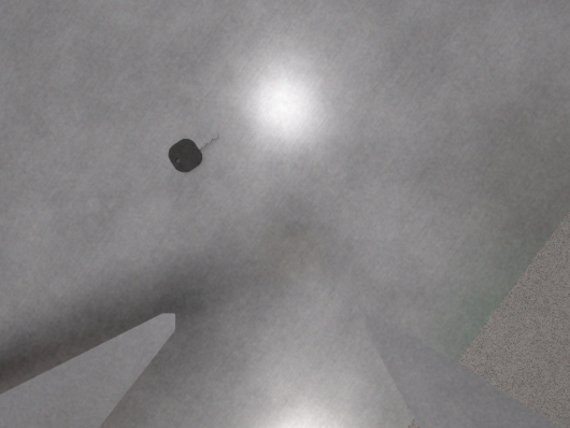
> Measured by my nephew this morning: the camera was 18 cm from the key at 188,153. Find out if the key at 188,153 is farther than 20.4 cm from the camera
No.
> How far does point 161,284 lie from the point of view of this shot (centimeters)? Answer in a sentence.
Point 161,284 has a depth from the camera of 18.3 cm.
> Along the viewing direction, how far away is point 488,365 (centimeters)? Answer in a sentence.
Point 488,365 is at a depth of 84.7 cm.
